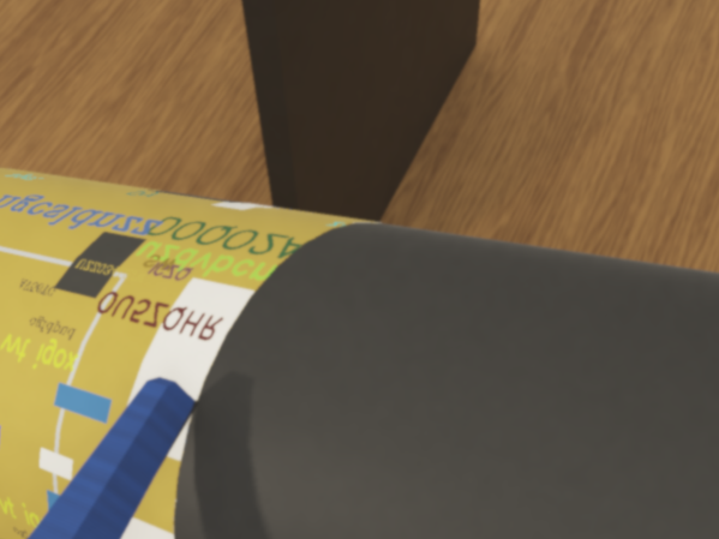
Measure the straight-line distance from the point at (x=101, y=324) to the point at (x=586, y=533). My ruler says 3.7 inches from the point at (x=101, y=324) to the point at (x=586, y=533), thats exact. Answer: 3.7 inches.
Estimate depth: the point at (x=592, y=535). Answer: Approximately 4.8 inches.
